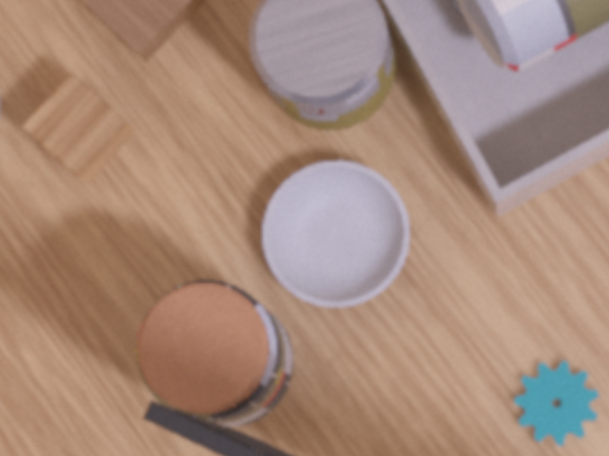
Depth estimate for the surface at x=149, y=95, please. 5.6ft
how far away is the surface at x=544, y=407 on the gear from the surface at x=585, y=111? 0.6ft
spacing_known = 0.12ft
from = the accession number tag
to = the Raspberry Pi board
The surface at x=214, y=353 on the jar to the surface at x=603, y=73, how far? 1ft
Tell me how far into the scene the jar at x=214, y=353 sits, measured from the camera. 5.1ft
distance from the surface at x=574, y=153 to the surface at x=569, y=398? 0.5ft
